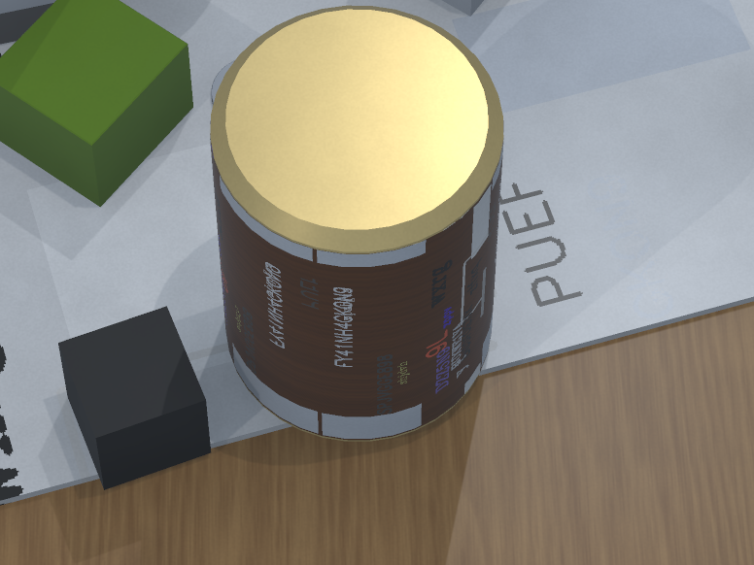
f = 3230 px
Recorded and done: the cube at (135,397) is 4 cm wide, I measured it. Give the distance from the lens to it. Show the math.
Real span ~ 4.0 cm (from the question)
Opposite edges: (76, 418), (195, 376)
Apparent span = sqrt((195 - 76)**2 + (418 - 376)**2) = 126 px
Distance from the camera = focal length * real span / apparent span = 3230 * 4.0 / 126 = 102.5 cm
